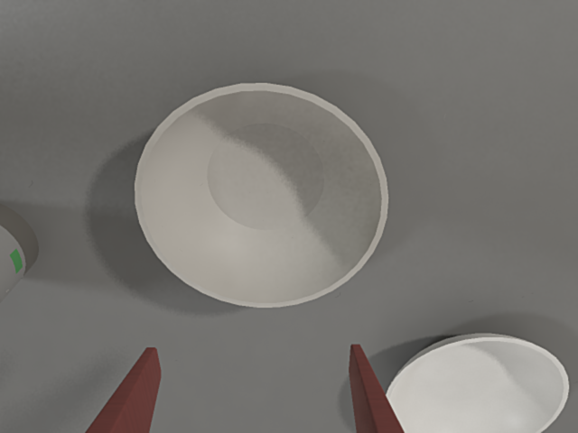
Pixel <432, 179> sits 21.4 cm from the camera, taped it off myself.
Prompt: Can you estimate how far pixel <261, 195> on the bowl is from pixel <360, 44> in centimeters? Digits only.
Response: 8

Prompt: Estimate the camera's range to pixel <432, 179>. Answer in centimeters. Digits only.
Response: 21.4

